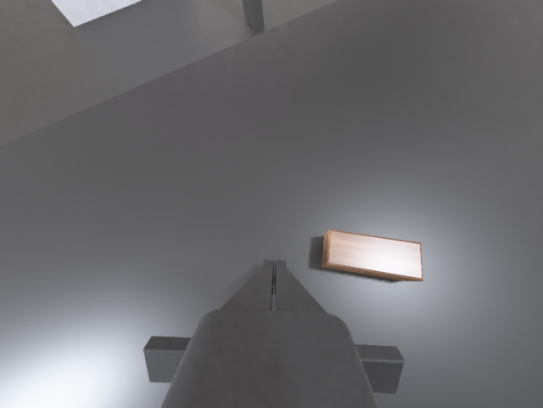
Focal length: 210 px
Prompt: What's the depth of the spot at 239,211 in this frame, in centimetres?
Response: 16.6

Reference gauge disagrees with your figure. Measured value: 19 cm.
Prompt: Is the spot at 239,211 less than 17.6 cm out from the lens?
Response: No.

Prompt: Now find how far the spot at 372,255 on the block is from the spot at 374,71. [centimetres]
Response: 21

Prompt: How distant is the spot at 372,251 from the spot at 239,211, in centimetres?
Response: 11.2

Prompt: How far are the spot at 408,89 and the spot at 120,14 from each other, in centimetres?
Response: 247.2

